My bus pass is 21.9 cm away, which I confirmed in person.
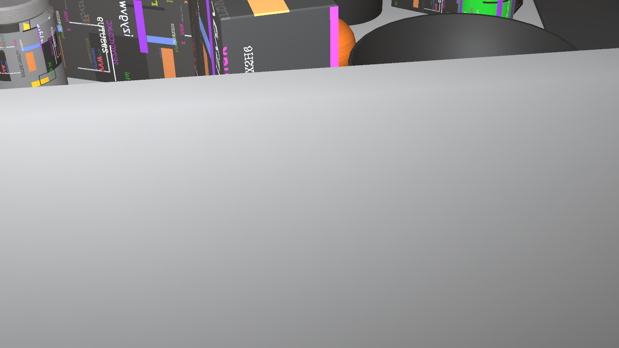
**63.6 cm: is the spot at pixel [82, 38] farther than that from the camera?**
Yes

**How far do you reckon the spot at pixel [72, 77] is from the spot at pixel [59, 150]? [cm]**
Taking depth into account, the spot at pixel [72, 77] and the spot at pixel [59, 150] are 55.8 cm apart.

